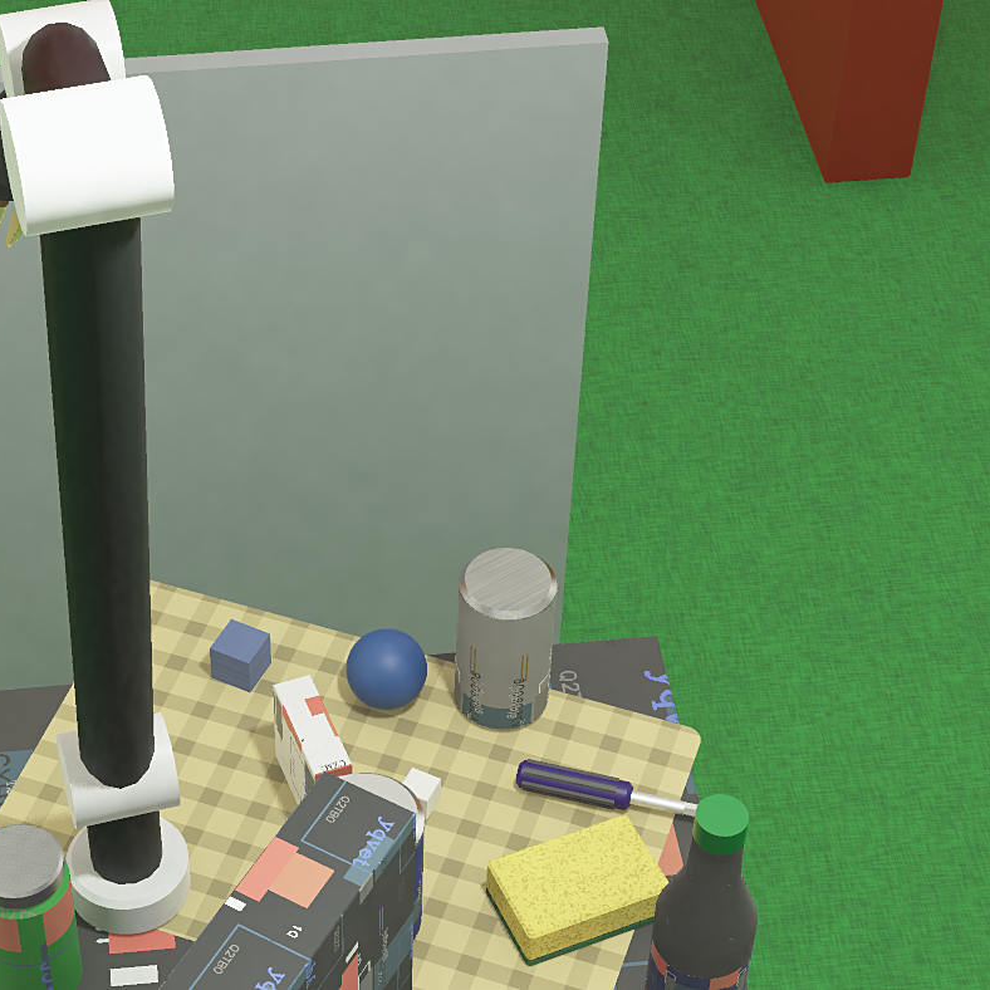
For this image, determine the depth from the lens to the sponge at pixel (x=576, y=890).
1.66 m from the camera.
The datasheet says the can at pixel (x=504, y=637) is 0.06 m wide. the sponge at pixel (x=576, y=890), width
0.07 m
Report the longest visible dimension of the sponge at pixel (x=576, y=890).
0.1 m end to end.
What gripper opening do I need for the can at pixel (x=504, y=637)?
No need to estimate: it's 0.06 m.
